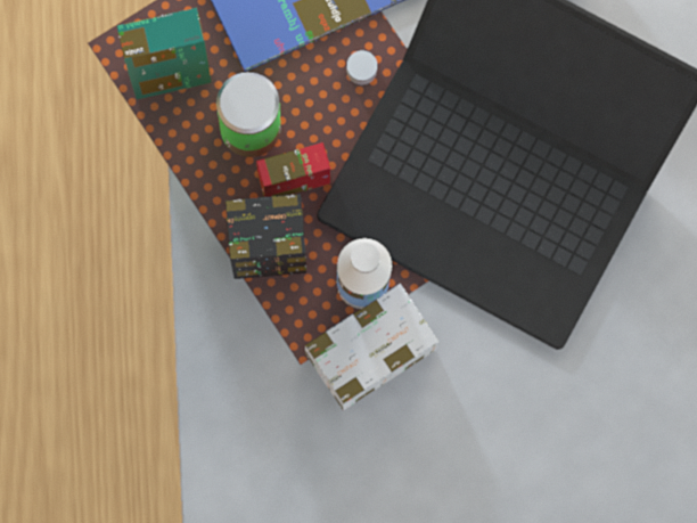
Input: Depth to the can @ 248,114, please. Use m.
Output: roughly 2.55 metres
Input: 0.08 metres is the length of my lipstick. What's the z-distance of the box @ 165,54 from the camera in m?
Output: roughly 2.53 metres
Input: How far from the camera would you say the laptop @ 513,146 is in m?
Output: roughly 2.66 metres
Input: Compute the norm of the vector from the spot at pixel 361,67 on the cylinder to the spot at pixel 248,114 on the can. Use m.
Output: roughly 0.18 metres
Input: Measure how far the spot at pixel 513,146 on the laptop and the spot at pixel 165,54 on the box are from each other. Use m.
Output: roughly 0.4 metres
